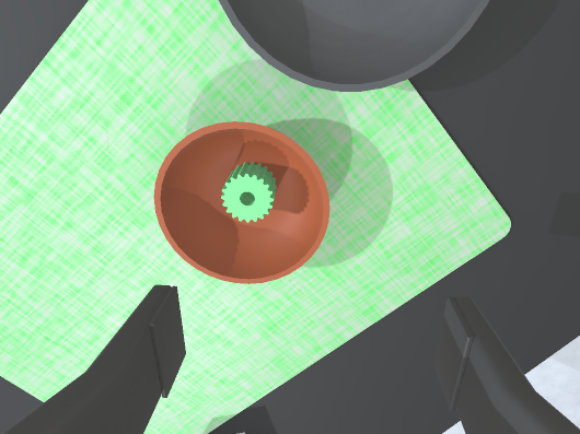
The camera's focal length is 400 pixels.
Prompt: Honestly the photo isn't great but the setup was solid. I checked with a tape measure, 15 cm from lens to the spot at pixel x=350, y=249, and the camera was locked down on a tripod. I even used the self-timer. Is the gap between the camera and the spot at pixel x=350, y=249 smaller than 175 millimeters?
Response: Yes.

